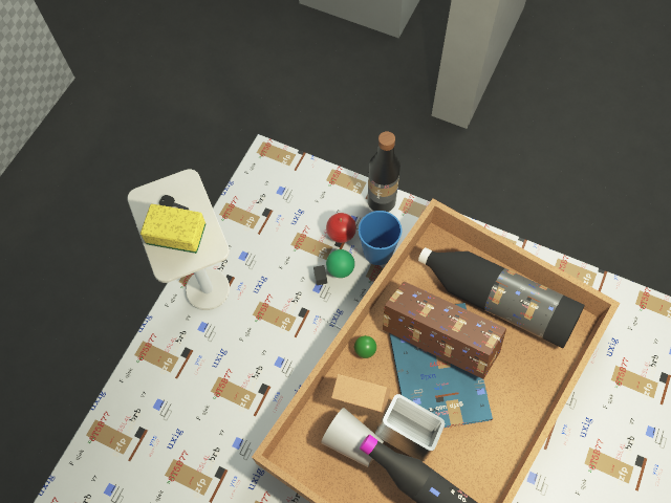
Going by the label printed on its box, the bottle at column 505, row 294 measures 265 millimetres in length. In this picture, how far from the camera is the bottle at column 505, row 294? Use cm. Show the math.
True size = 26.5 cm, as given
Endpoints: (421, 255), (574, 326)
Size in pixels = √((574 − 421)² + (326 − 255)²) = 169 px
Focal length ≈ 730 px
Depth = focal length × true size ÷ size in pixels = 730 × 26.5 ÷ 169 = 114.5 cm
